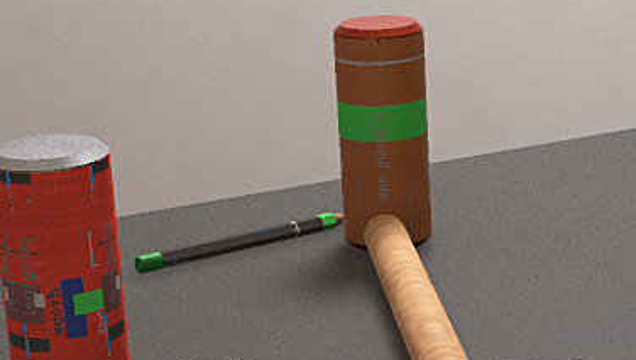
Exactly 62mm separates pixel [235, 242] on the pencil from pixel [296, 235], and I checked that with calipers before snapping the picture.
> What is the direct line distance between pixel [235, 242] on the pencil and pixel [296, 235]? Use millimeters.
62
